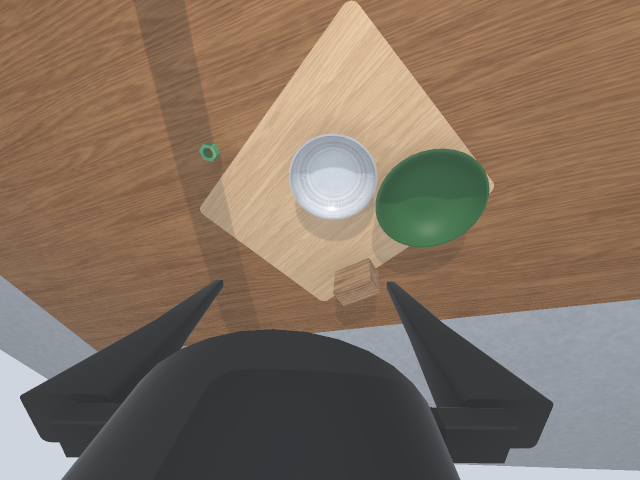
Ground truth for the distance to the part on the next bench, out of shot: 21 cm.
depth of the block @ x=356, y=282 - 47 cm
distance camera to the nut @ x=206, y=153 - 42 cm
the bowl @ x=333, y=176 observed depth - 41 cm
